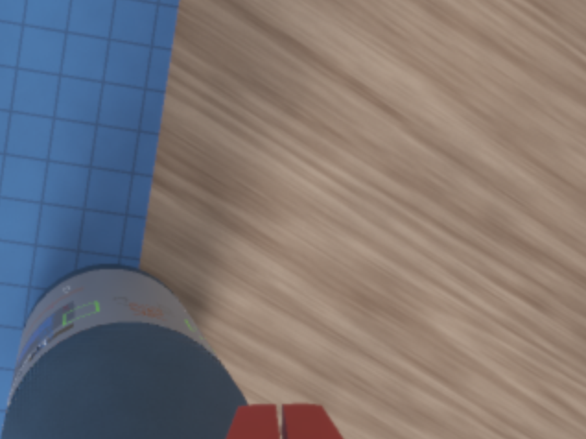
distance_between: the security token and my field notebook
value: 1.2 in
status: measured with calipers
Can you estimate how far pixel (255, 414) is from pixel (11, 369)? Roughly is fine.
About 10 in apart.

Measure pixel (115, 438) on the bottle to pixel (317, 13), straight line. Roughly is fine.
Straight line: 8 in.

